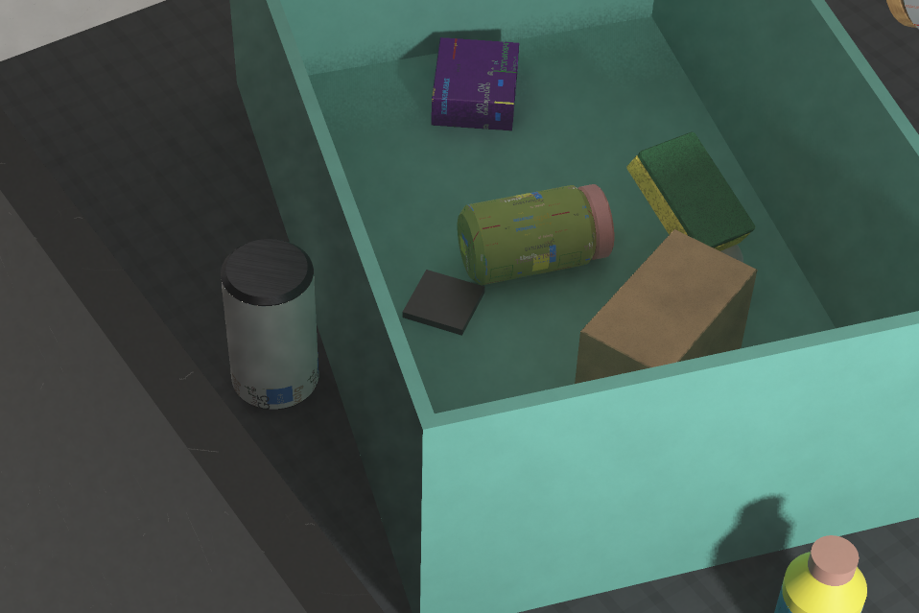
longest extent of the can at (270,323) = 0.13m
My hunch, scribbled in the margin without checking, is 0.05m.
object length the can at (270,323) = 0.13m
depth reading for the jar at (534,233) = 1.4m
